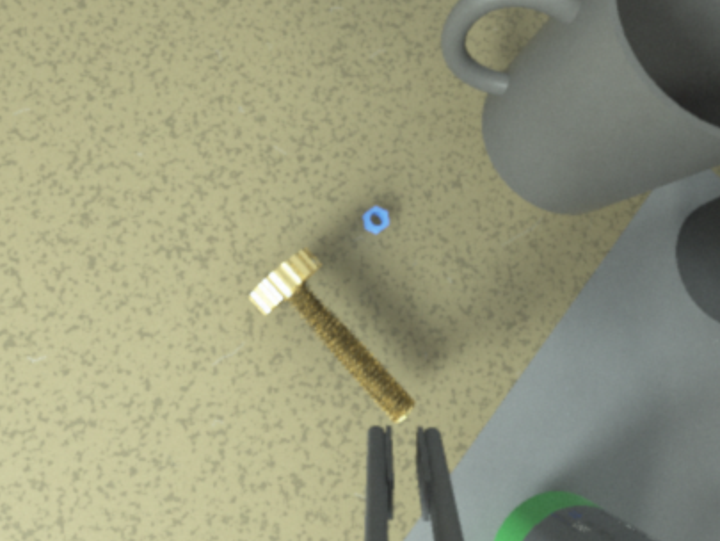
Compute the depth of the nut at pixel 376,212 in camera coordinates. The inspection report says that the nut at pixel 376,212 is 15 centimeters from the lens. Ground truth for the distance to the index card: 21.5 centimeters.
15 centimeters
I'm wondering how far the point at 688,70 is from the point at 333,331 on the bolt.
approximately 15.1 centimeters
